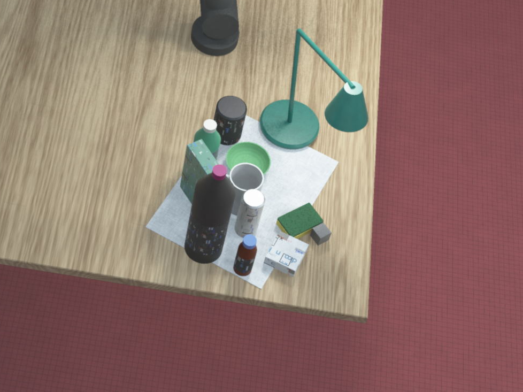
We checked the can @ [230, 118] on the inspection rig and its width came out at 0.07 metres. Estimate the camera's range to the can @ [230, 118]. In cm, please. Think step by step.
Actual size ≈ 7.0 cm (from the question)
Endpoints: (214, 117), (243, 123)
Size in the image = sqrt((243 - 214)^2 + (123 - 117)^2) = 30 px
Focal length ≈ 1230 px
Distance = focal length * actual size / size in the image = 1230 * 7.0 / 30 = 287.0 cm
